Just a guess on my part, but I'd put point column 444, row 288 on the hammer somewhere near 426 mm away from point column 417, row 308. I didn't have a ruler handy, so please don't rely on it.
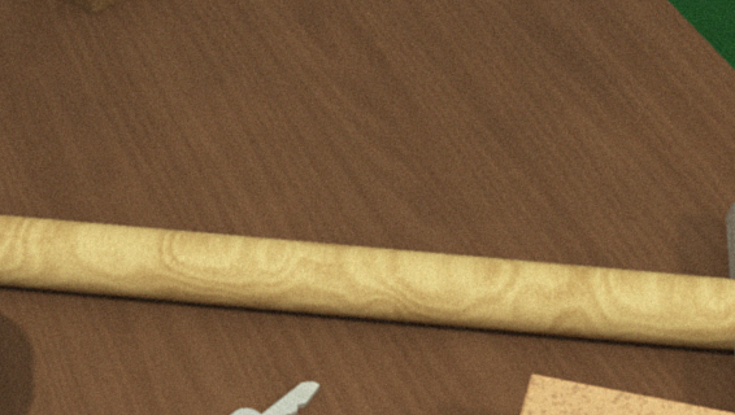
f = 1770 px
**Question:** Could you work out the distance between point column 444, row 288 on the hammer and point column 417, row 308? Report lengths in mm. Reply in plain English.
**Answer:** It comes to 12 mm.

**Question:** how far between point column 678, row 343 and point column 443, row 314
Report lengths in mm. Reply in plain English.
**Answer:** roughly 82 mm

